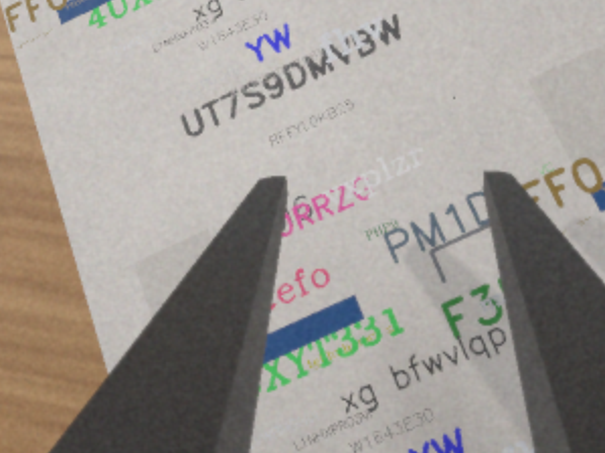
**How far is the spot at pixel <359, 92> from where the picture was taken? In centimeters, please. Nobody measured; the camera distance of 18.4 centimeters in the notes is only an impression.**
Around 15 centimeters

